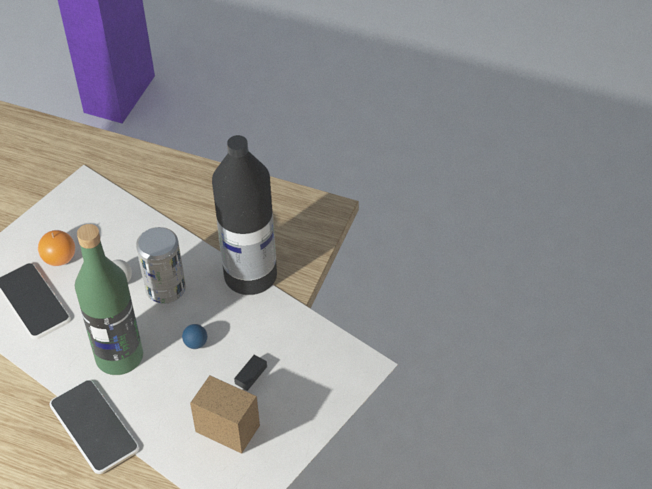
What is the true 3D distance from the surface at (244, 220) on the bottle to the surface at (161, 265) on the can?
About 0.16m
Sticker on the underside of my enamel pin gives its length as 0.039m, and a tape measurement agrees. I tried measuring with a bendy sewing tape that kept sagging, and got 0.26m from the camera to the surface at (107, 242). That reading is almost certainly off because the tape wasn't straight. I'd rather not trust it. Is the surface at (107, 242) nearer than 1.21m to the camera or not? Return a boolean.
False
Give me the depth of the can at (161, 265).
About 1.95m
